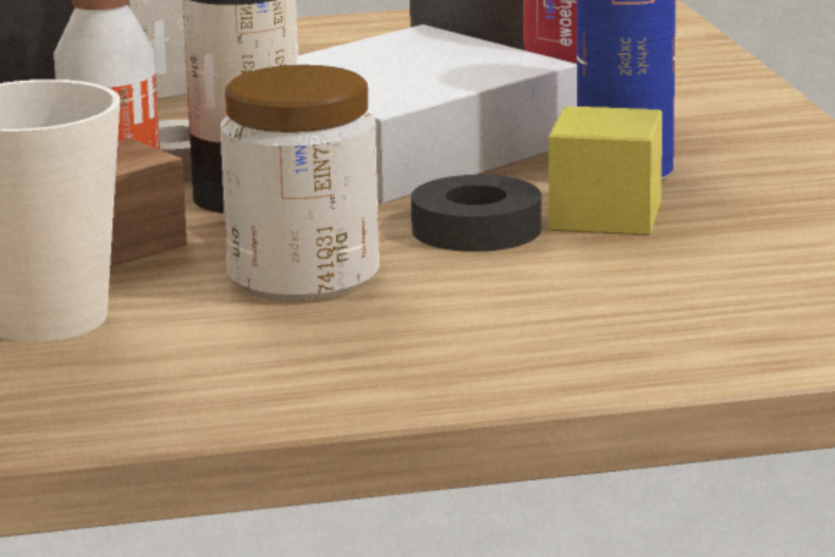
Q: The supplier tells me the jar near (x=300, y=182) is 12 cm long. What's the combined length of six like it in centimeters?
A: 72 cm
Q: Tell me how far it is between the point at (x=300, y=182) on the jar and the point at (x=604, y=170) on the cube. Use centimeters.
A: 18.5 cm
